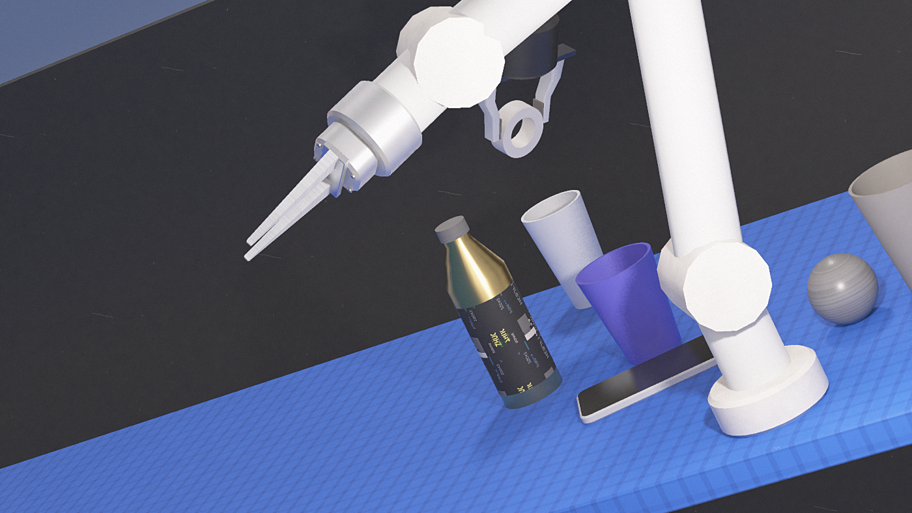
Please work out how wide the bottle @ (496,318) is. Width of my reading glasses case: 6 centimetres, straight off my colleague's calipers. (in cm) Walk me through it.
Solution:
Distance from the camera ~ 275.6 cm
Opposite edges: (464, 324), (521, 296)
Size in pixels = sqrt((521 - 464)**2 + (324 - 296)**2) = 64 px
Focal length ~ 2920 px
Physical size = distance from the camera * size in pixels / focal length = 275.6 * 64 / 2920 = 6.0 cm
